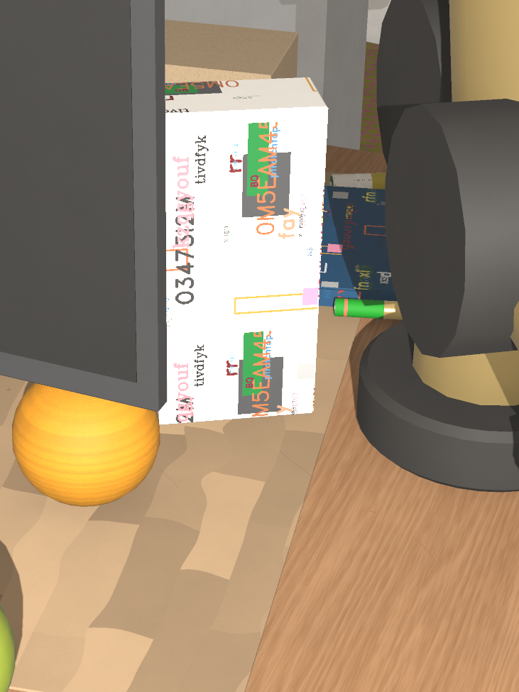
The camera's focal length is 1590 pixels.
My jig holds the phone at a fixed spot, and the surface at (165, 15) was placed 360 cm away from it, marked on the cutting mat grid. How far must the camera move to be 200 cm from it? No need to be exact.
160 cm
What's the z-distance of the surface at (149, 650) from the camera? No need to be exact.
81 cm
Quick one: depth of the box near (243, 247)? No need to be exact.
94 cm
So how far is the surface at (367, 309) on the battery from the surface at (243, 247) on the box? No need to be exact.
19 cm
